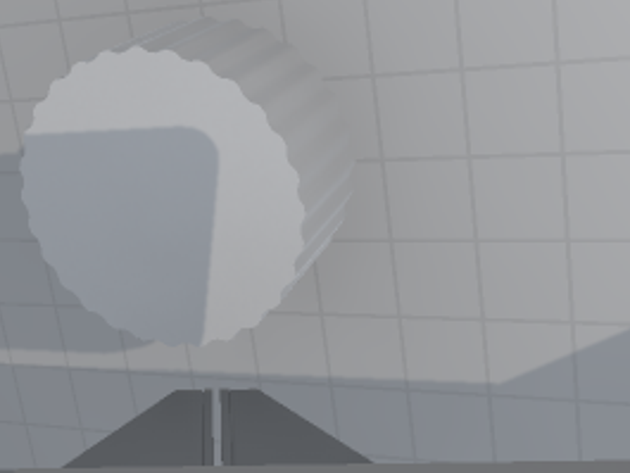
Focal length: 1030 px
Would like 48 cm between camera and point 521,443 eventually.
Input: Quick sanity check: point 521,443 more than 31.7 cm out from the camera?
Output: No
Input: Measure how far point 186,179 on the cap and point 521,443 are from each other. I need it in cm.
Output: About 6.4 cm
